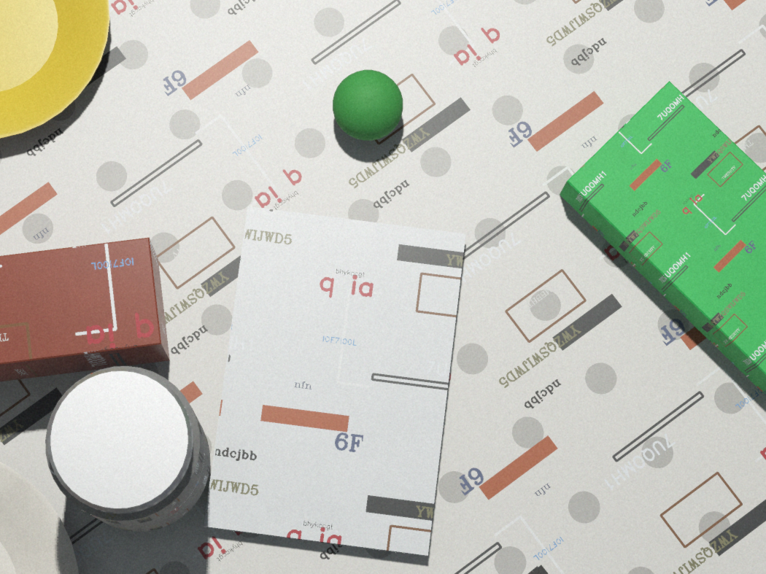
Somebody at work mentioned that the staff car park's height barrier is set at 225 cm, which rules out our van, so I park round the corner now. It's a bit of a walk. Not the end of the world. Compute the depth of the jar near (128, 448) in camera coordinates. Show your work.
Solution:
True size: about 8.3 cm
Edges: (92, 515), (166, 380)
Size in pixels = sqrt((166 - 92)^2 + (515 - 380)^2) = 154 px
Focal length: about 2090 px
Depth = focal length * true size / size in pixels = 2090 * 8.3 / 154 = 112.6 cm
